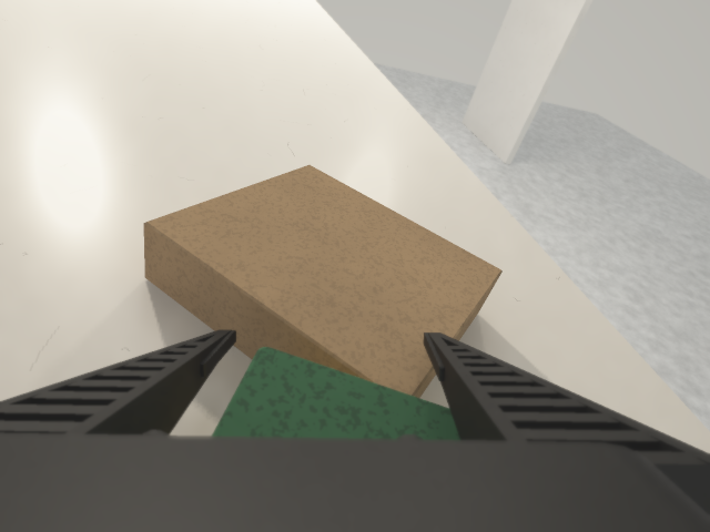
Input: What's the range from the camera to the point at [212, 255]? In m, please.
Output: 0.167 m
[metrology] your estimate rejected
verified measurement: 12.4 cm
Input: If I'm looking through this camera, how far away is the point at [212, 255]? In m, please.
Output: 0.124 m
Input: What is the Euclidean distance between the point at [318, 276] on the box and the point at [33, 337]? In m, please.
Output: 0.075 m
